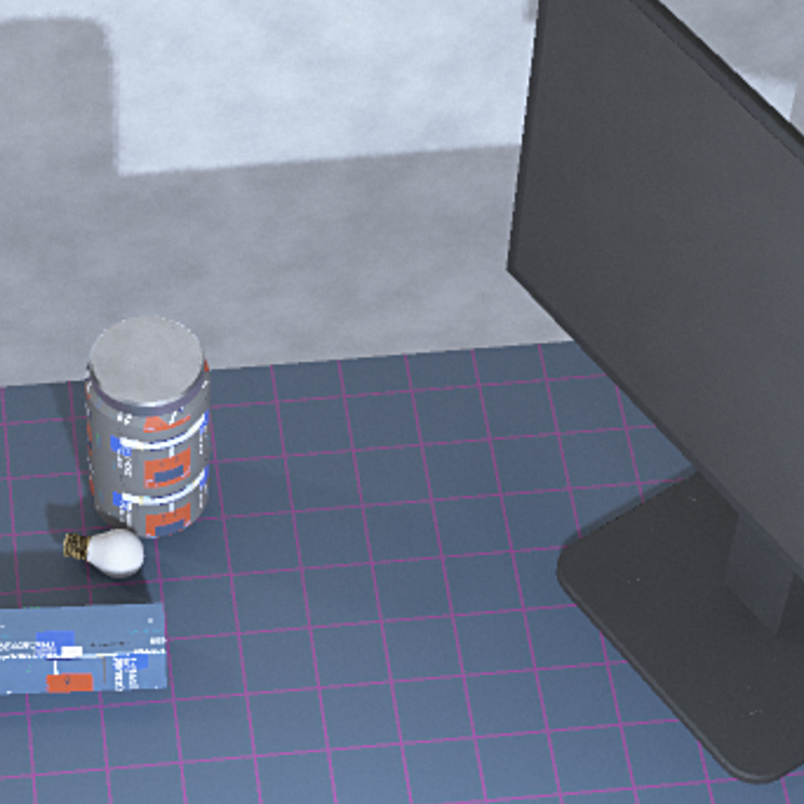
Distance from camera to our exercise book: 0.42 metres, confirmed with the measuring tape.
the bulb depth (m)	2.09
